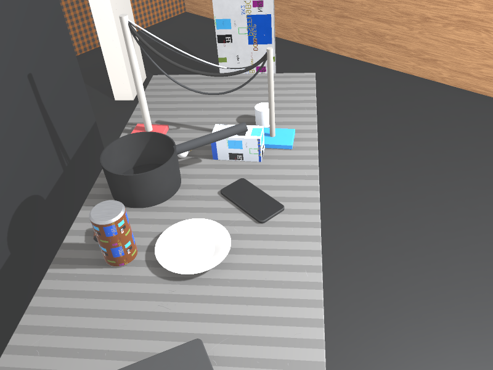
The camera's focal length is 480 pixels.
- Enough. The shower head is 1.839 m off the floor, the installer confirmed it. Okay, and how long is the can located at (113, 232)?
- 0.13 m
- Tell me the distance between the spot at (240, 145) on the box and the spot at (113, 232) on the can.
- 0.402 m
